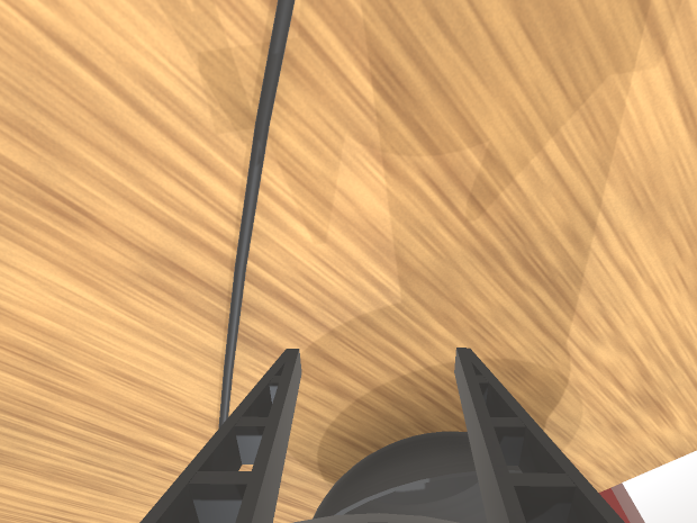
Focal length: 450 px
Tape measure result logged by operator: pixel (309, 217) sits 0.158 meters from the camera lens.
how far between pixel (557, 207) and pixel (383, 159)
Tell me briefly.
Straight line: 0.07 meters.
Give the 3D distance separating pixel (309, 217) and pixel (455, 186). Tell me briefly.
0.052 meters
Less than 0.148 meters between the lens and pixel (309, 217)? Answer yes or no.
no
